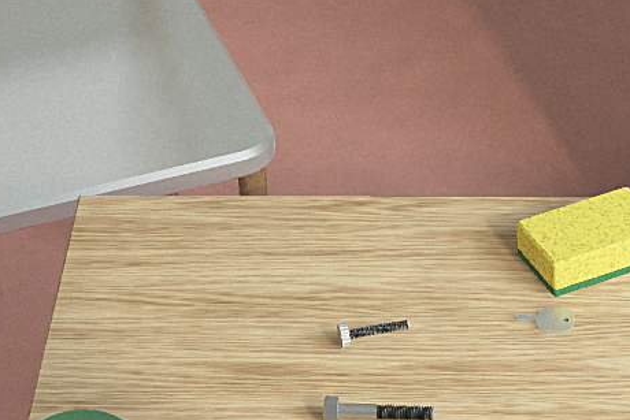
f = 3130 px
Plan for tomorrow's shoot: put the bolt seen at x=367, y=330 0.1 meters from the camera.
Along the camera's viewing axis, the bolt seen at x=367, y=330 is 2.36 meters out.
